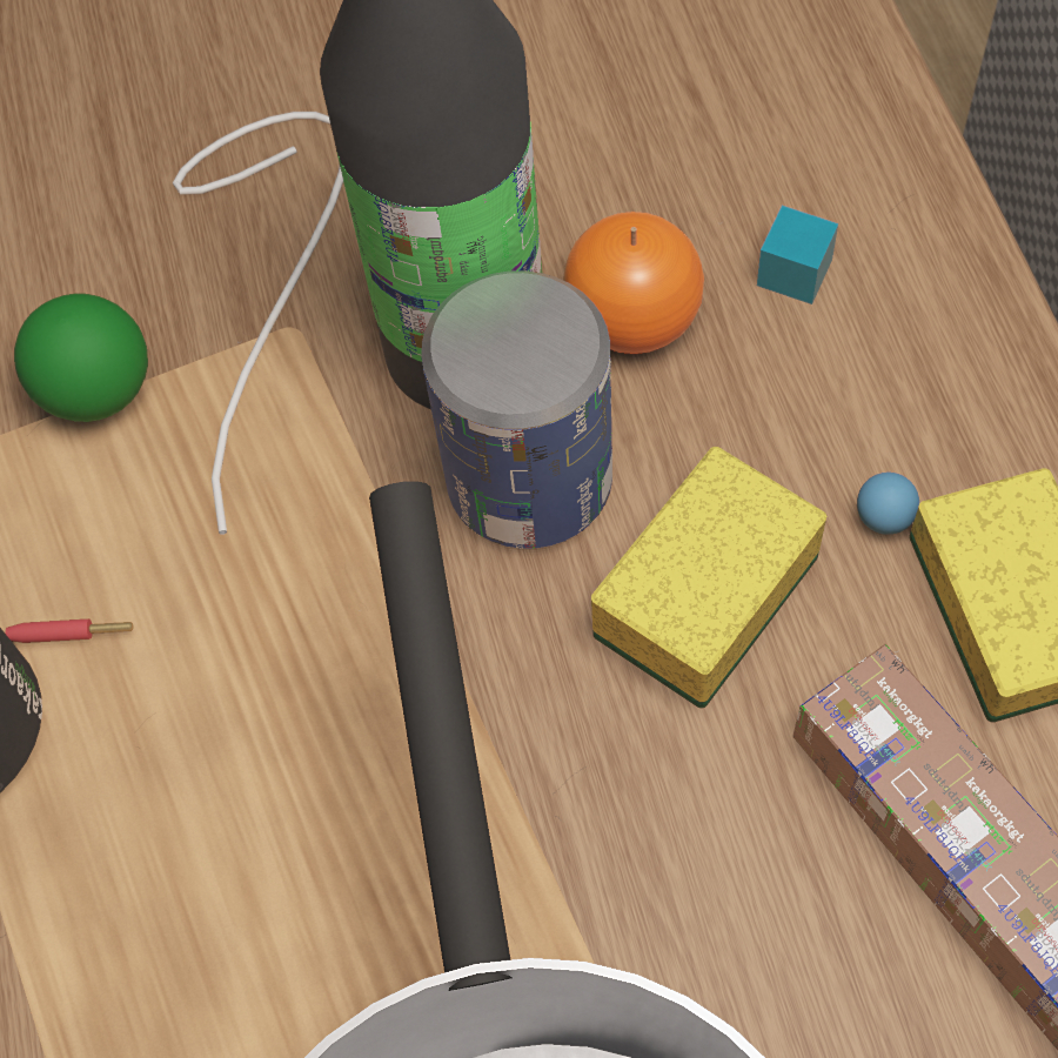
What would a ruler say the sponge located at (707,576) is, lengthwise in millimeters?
Approx. 96 millimeters

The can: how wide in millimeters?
Approx. 70 millimeters

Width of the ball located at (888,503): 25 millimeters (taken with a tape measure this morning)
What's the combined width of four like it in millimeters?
100 millimeters

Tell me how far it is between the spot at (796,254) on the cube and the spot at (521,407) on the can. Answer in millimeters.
Approx. 188 millimeters

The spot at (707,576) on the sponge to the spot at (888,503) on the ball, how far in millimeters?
Approx. 87 millimeters

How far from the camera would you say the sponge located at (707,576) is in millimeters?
Approx. 669 millimeters

